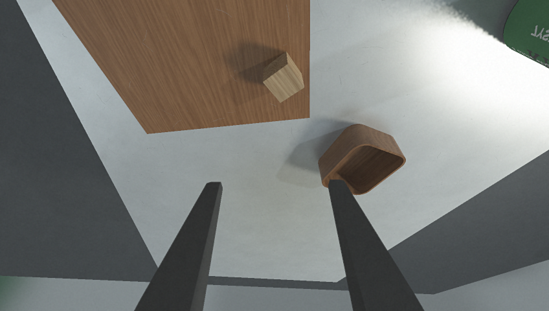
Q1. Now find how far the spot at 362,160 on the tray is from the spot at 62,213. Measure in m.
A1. 2.69

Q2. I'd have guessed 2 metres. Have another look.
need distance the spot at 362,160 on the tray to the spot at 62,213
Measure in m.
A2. 2.69

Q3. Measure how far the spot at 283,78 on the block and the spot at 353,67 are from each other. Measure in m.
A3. 0.08

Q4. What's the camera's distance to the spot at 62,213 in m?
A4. 1.97

